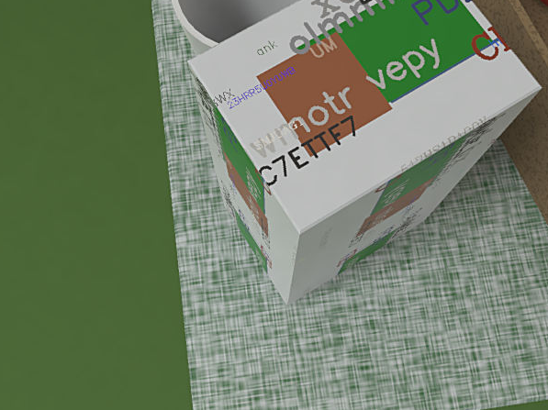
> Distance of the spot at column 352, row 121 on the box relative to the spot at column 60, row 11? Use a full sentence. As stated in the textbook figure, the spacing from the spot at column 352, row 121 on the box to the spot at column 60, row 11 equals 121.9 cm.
The spot at column 352, row 121 on the box and the spot at column 60, row 11 are 121.9 cm apart.
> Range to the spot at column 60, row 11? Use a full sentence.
The spot at column 60, row 11 is at a depth of 125.1 cm.
